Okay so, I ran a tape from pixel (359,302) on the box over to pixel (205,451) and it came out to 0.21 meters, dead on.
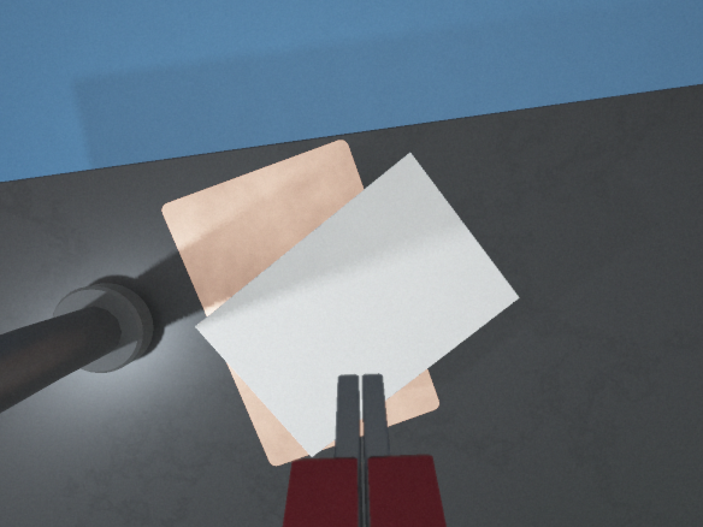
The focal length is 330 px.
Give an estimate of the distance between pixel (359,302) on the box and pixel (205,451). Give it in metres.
0.21 meters

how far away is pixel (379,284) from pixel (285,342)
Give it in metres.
About 0.068 meters

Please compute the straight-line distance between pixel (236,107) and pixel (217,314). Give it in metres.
About 0.643 meters

